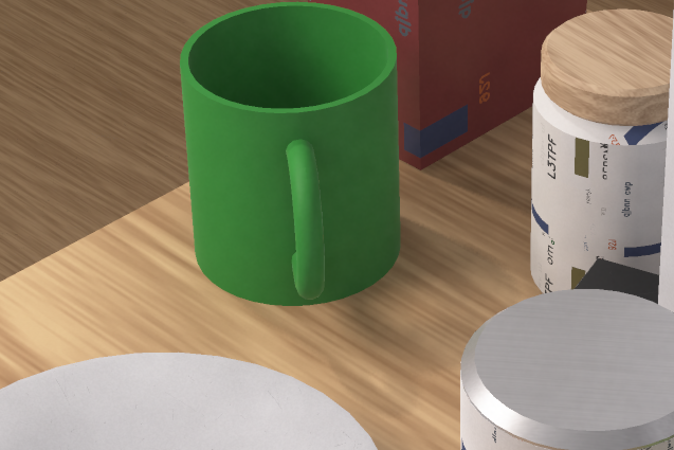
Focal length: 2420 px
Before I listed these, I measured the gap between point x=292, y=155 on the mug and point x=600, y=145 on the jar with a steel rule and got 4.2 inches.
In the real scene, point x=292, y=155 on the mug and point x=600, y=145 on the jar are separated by 4.2 inches, point to point.
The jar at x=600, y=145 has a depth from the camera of 32.6 inches.
